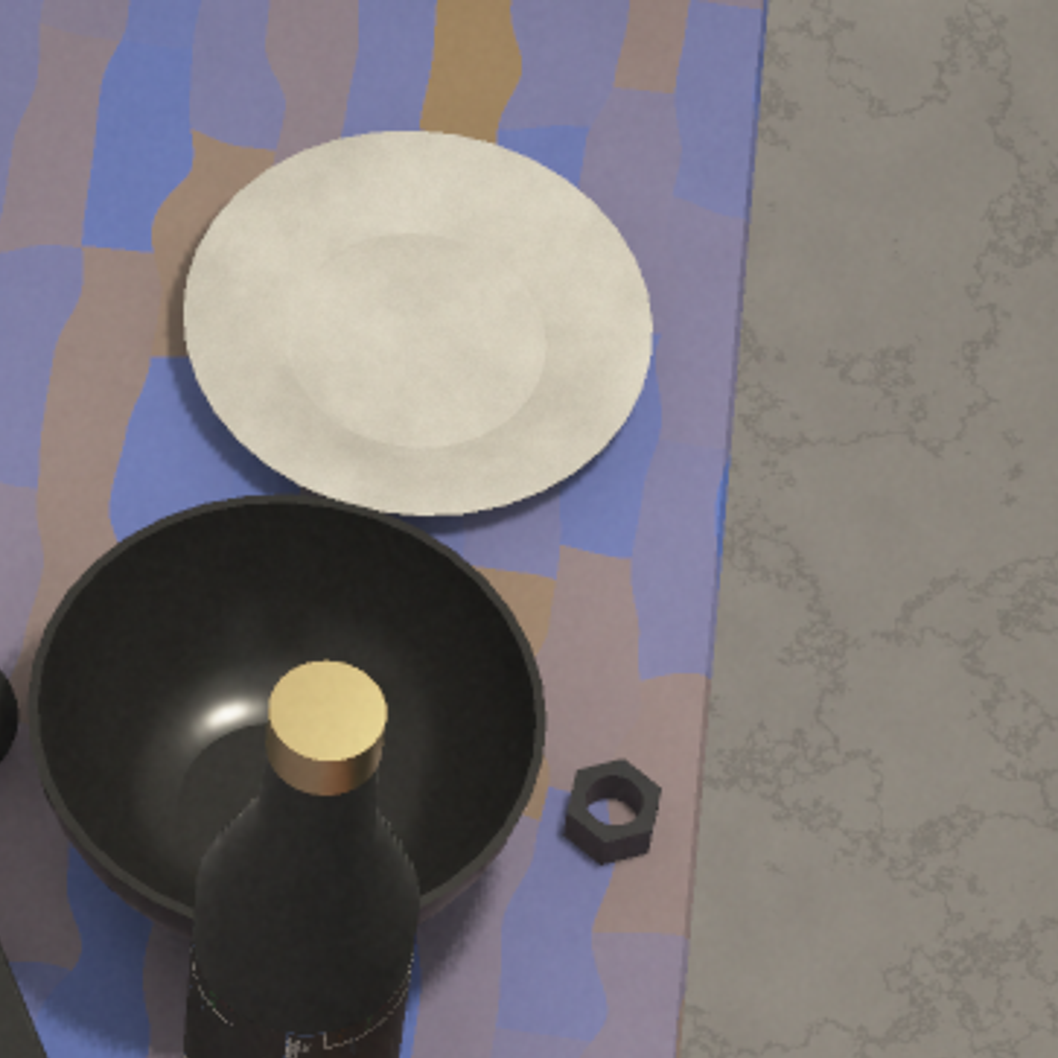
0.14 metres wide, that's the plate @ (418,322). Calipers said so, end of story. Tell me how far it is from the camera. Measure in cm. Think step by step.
Real span ~ 14.0 cm, as given
Endpoints: (185, 323), (651, 323)
Span in pixels = 651 - 185 = 466 px
Focal length ~ 6510 px
Distance from the camera = focal length * real span / span in pixels = 6510 * 14.0 / 466 = 195.6 cm
